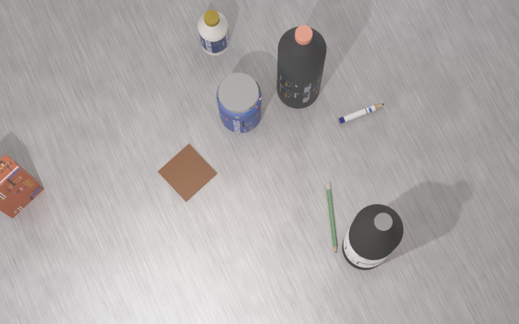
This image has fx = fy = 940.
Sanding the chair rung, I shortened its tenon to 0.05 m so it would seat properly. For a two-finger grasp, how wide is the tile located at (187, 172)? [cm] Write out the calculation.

Depth ≈ 187.8 cm
Opposite edges: (172, 186), (203, 158)
Apparent size = √((203 - 172)² + (186 - 158)²) = 42 px
Real size = depth × apparent size / focal length = 187.8 × 42 / 940 = 8.4 cm
